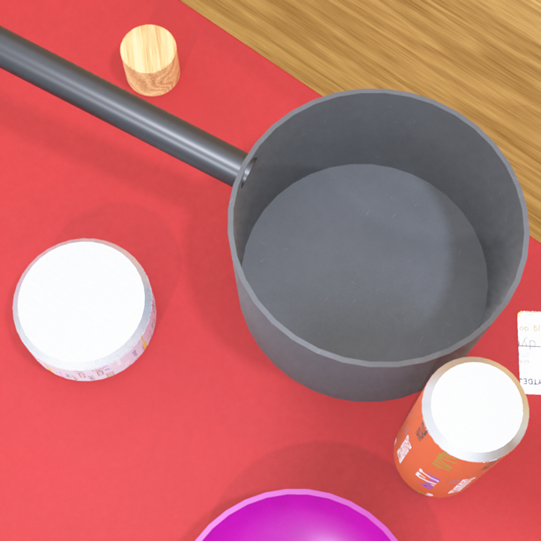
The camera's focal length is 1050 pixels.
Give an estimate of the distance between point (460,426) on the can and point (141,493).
Around 0.217 m.

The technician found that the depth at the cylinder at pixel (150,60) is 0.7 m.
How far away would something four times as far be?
That would be 2.8 m.

